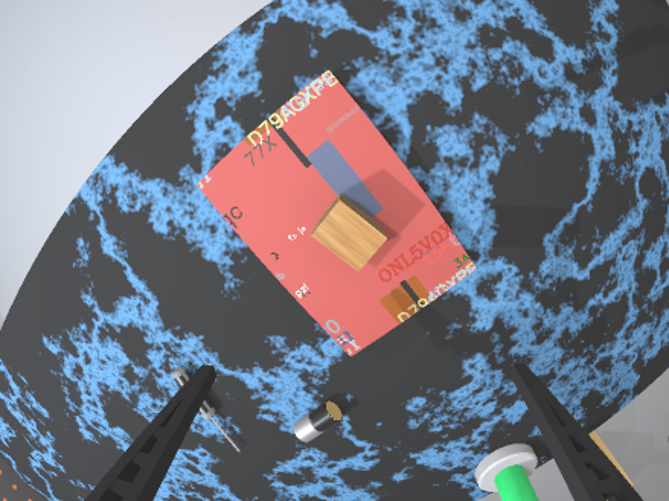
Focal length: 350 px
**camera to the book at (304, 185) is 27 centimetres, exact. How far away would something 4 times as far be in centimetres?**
It works out to 108 centimetres.

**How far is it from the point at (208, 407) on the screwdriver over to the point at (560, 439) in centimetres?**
It comes to 37.1 centimetres.

